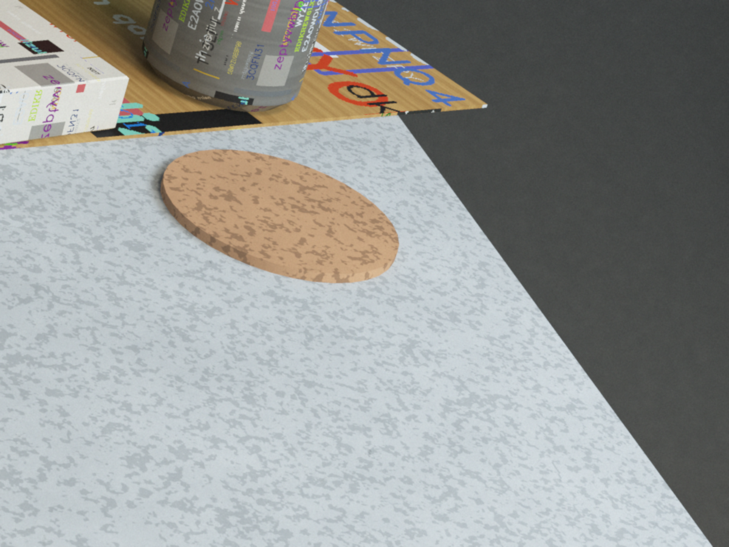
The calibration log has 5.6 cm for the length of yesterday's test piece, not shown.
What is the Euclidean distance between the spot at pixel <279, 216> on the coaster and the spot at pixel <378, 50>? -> The distance is about 22.2 cm.
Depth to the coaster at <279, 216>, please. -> Approximately 74.6 cm.
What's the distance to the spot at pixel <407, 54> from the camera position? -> 95.6 cm or so.
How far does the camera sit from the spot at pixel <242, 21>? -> Depth: 80.2 cm.
